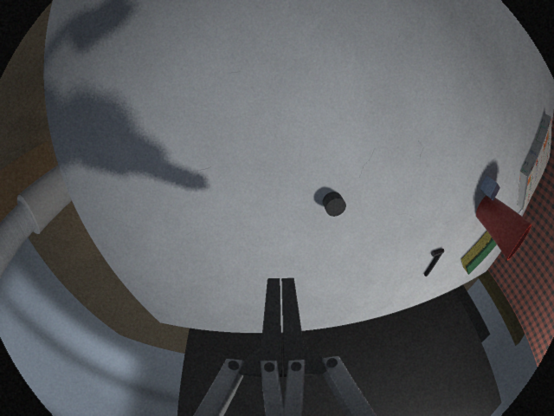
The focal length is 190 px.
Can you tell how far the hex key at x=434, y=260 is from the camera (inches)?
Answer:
9.2 inches
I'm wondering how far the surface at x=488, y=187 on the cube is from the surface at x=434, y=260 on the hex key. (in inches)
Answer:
5.9 inches
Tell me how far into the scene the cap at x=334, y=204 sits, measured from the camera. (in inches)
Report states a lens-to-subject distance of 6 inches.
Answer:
6 inches
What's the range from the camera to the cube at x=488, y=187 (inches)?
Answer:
5.9 inches
